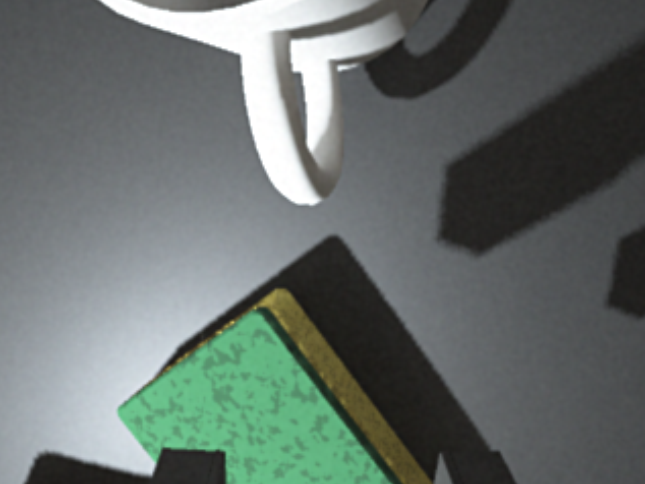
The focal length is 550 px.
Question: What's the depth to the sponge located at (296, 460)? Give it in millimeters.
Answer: 167

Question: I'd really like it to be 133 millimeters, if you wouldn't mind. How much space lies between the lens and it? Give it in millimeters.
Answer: 167

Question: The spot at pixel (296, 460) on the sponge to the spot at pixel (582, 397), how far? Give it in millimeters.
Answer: 99

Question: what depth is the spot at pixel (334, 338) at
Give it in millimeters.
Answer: 185

